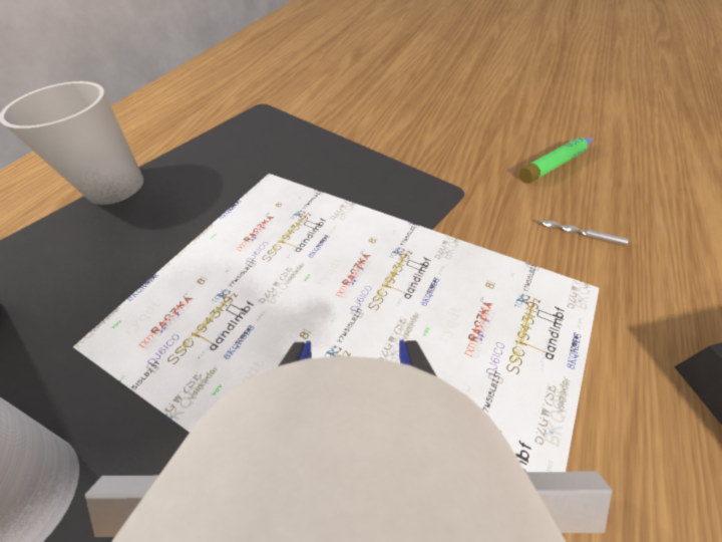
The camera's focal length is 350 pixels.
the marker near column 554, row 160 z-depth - 31.5 centimetres
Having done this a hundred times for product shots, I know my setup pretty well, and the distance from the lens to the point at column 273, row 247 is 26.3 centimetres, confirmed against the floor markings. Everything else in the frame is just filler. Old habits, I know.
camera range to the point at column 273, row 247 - 26.3 centimetres
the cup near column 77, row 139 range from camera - 25.3 centimetres
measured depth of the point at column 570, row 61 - 43.7 centimetres
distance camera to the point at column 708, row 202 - 27.3 centimetres
